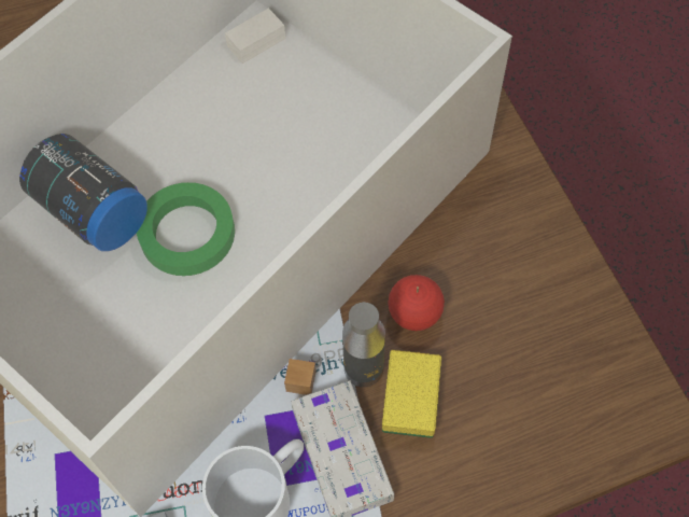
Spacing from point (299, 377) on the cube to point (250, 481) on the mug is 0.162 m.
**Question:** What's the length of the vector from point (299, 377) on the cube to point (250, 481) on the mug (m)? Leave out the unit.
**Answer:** 0.162

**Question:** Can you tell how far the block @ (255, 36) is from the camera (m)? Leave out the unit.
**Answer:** 1.731

